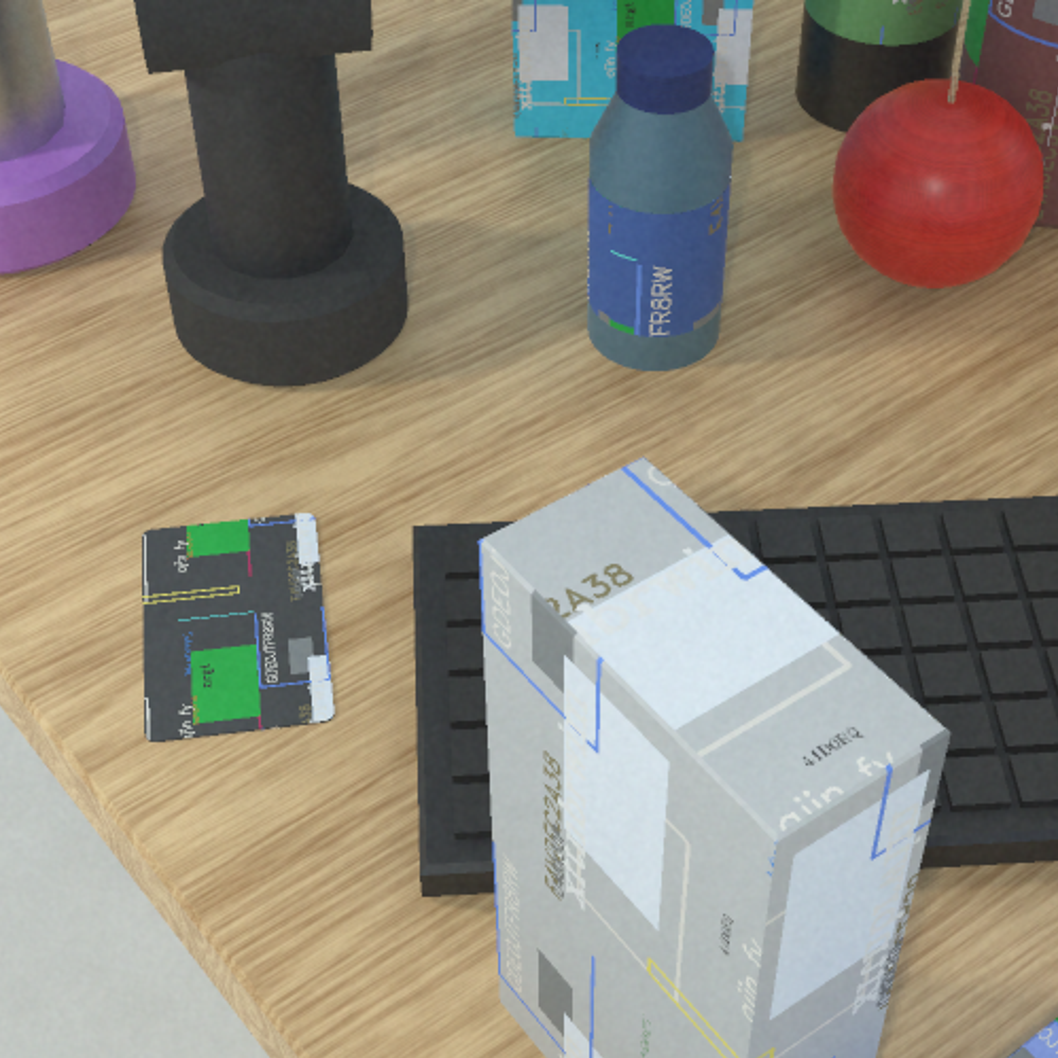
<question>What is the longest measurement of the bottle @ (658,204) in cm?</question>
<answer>11.4 centimetres</answer>
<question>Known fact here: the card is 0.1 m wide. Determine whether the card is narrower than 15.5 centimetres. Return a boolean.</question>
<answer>true</answer>
